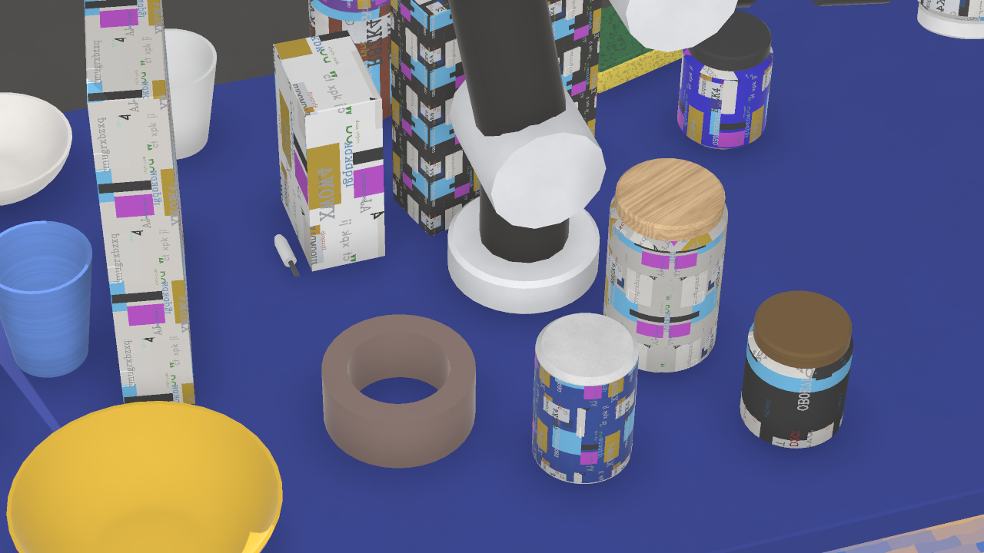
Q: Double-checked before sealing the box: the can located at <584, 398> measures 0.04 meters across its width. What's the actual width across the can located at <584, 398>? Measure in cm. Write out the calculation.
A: Real size = 4.0 cm, as given
No estimate is needed, so the answer is 4.0 cm.
